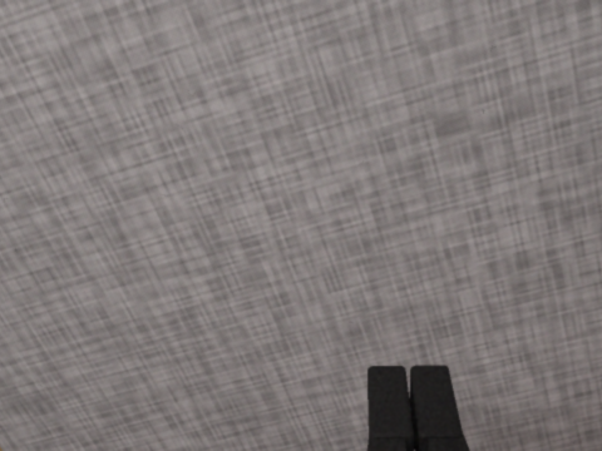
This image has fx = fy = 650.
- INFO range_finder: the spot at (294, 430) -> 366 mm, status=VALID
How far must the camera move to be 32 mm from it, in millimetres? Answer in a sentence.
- That comes to 334 mm.
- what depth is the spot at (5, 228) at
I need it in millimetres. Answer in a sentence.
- Along the camera's viewing axis, the spot at (5, 228) is 318 mm out.
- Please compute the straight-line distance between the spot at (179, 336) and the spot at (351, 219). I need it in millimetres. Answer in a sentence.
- The segment joining the spot at (179, 336) and the spot at (351, 219) has a length of 112 mm.
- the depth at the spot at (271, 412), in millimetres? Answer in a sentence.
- The camera is separated from the spot at (271, 412) by 361 mm.
